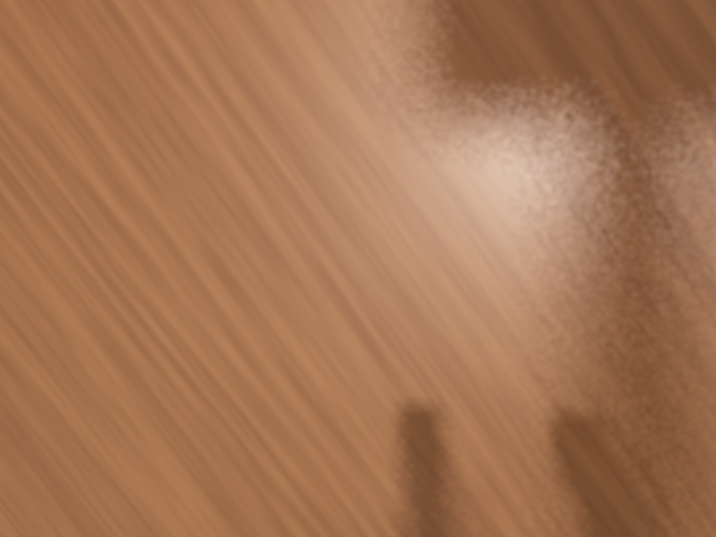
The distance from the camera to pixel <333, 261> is 14 centimeters.
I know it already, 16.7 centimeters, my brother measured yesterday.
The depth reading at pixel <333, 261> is 16.7 centimeters.
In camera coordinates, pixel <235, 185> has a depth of 16.8 centimeters.
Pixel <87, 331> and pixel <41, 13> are 6.2 centimeters apart.
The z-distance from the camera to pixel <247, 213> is 16.9 centimeters.
